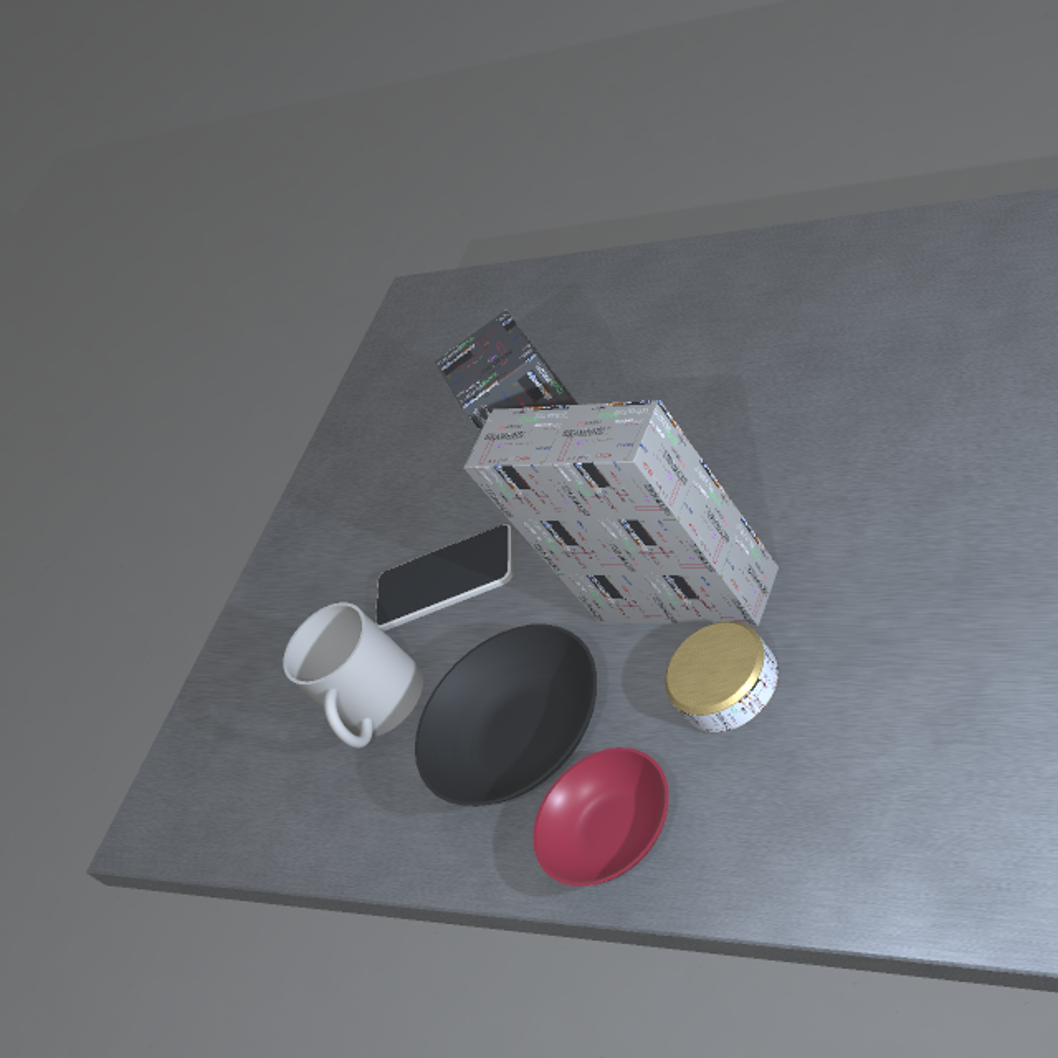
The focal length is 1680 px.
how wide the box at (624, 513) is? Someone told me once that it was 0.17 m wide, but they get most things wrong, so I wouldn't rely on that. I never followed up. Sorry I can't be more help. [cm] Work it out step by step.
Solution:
Distance from the camera ~ 130.9 cm
Edge pixels: (538, 407), (725, 621)
Span in pixels = sqrt((725 - 538)**2 + (621 - 407)**2) = 284 px
Actual span = distance from the camera * span in pixels / focal length = 130.9 * 284 / 1680 = 22.1 cm
